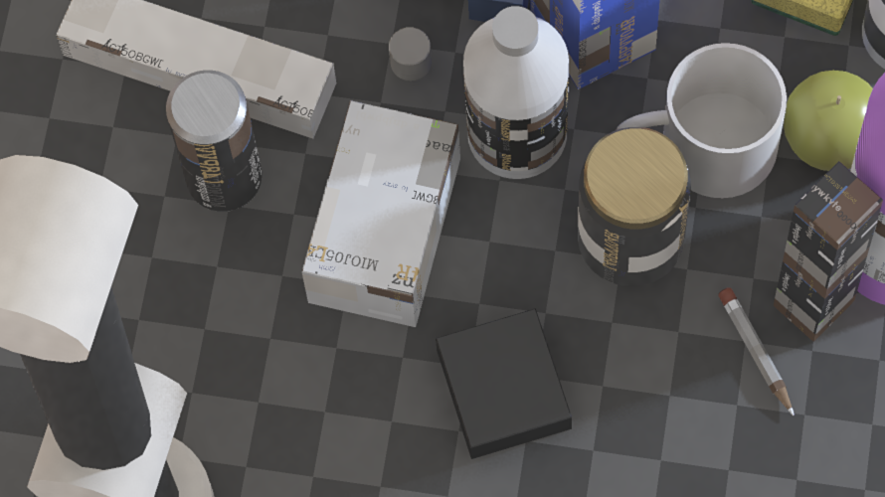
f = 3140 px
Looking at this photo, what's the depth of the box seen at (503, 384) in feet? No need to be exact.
7 feet
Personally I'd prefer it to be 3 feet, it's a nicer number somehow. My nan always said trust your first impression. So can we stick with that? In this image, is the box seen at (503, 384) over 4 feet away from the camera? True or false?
true
